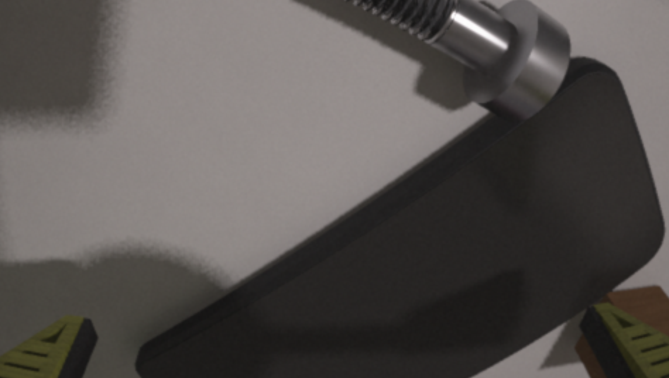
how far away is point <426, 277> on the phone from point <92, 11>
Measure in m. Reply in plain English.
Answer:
Somewhere around 0.1 m.
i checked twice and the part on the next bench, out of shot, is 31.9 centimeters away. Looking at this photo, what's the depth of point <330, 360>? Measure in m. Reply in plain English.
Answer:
Maybe 0.131 m.
